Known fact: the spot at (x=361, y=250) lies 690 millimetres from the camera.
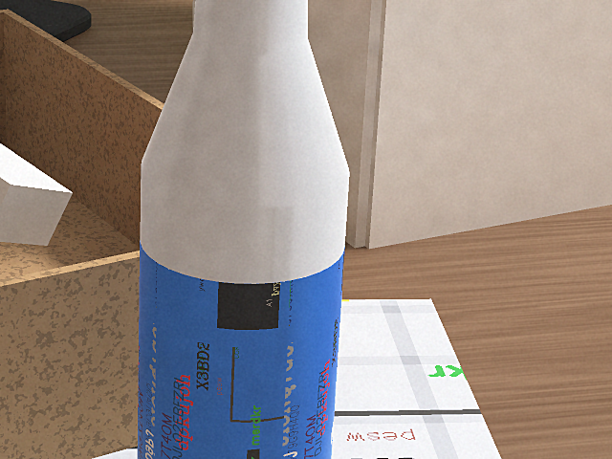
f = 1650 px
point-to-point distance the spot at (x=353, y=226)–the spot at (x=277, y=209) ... 287 millimetres.
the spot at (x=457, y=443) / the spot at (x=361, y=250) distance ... 158 millimetres.
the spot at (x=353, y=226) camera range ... 690 millimetres.
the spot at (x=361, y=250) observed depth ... 690 millimetres.
